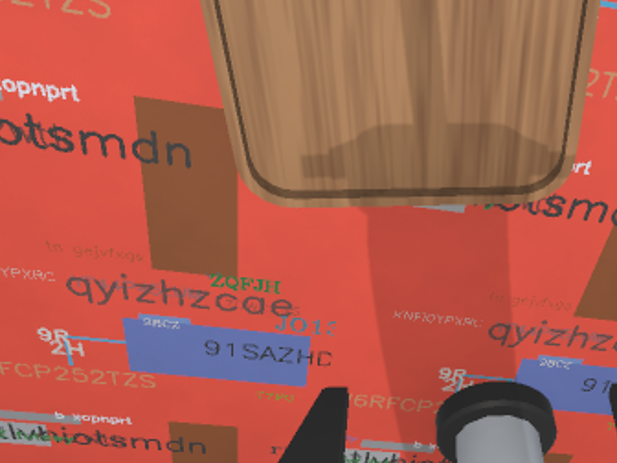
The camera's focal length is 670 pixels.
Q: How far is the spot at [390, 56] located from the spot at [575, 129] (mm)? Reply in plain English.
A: About 100 mm.
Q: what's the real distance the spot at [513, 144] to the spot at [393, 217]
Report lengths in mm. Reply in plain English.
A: Roughly 81 mm in a straight line.
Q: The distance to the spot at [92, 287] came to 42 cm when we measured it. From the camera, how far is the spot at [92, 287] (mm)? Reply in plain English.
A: That's 420 mm.
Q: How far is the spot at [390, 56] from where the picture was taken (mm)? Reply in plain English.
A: 305 mm from the camera.
